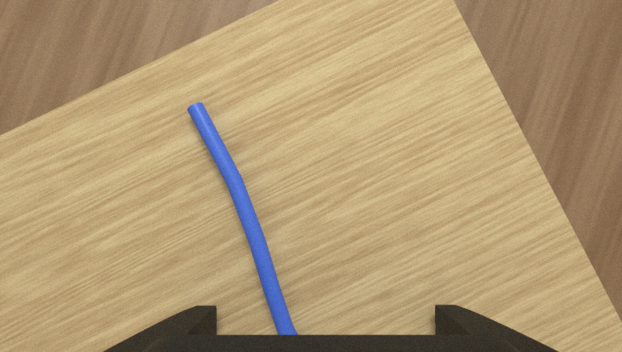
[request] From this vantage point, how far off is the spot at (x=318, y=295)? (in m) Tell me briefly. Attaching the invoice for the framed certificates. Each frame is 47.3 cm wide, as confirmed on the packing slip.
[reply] Somewhere near 0.155 metres.
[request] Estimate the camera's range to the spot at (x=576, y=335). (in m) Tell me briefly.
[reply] Roughly 0.153 metres from the viewpoint.
